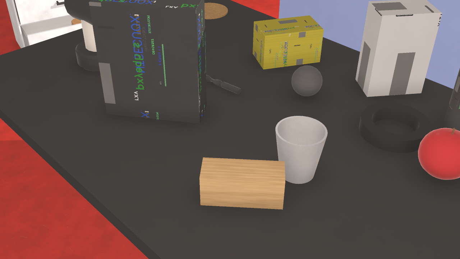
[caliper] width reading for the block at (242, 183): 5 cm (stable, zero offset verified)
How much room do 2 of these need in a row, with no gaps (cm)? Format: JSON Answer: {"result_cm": 10}
